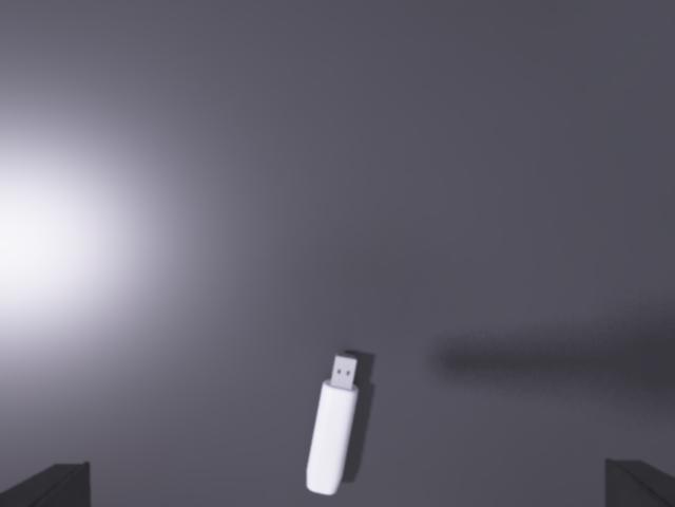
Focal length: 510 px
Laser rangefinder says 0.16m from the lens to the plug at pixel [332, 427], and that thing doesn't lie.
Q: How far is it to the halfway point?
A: It works out to 0.08m.
